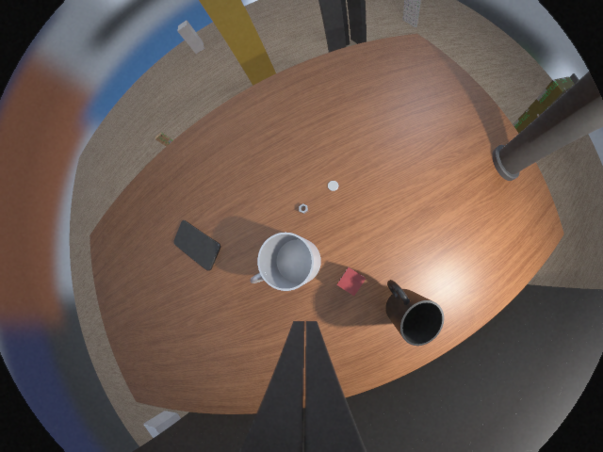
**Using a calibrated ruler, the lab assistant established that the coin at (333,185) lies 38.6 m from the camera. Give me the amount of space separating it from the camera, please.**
About 38.6 cm, going by the photo. Is 38.6 m a typo?

